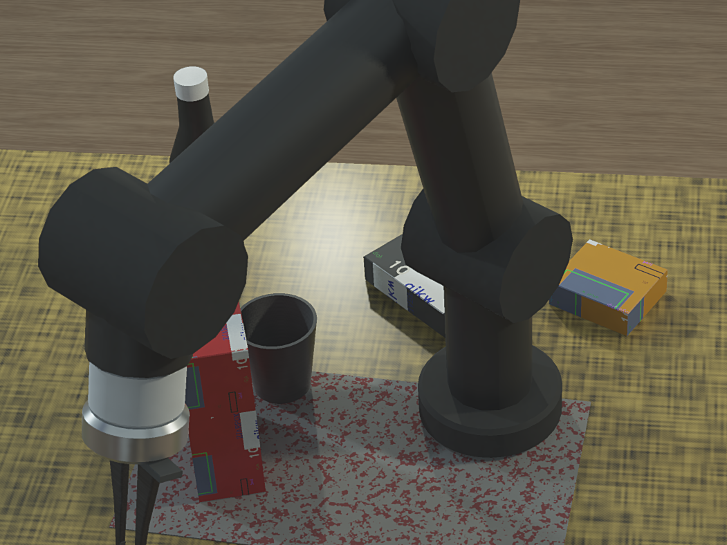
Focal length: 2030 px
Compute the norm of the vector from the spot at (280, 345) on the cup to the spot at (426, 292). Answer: 0.15 meters
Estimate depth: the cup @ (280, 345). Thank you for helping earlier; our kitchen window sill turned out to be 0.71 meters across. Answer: 1.85 meters
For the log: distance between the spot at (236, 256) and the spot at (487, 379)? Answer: 0.43 meters
